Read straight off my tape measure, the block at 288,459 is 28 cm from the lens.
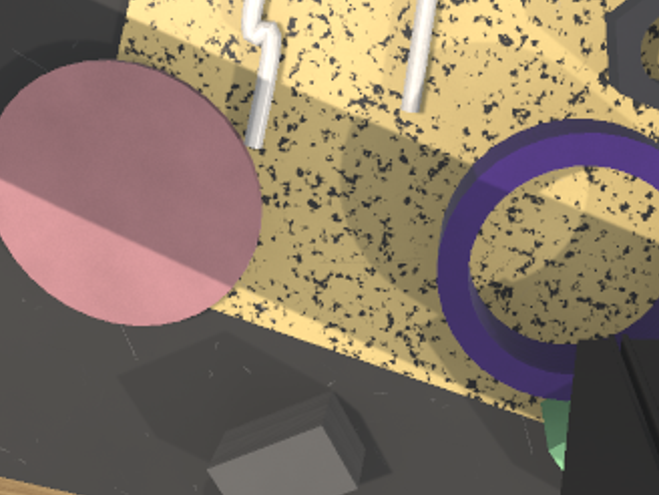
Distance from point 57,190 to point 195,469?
Around 11.5 cm.
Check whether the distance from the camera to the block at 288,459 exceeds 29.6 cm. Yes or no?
No.
